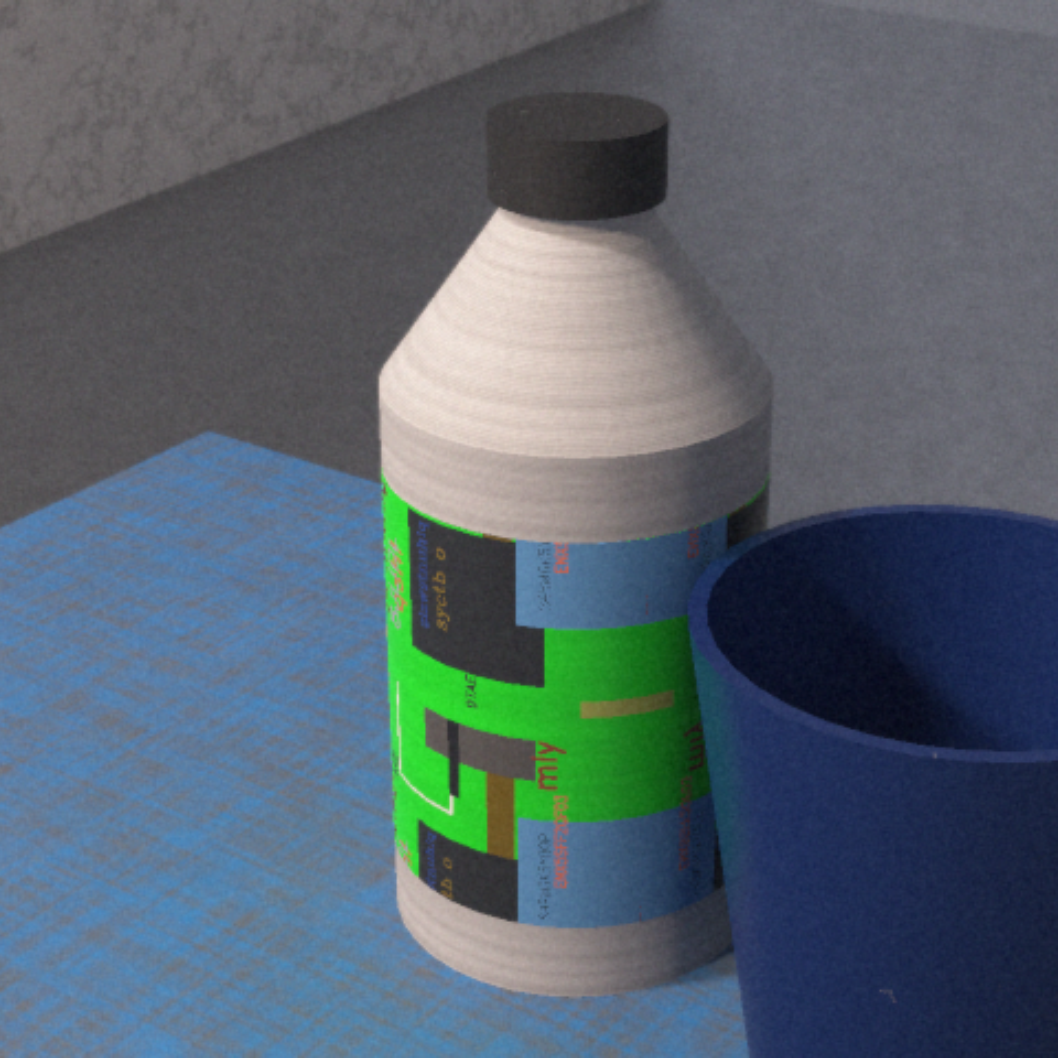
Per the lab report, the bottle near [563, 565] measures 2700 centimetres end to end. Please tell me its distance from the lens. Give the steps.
2700 centimetres can't be right, so I'll go by the picture.
True size ≈ 15.8 cm
Edges: (576, 93), (576, 995)
Size in pixels = 995 − 93 = 902 px
Focal length ≈ 2260 px
Distance = focal length × true size / size in pixels = 2260 × 15.8 / 902 = 39.6 cm
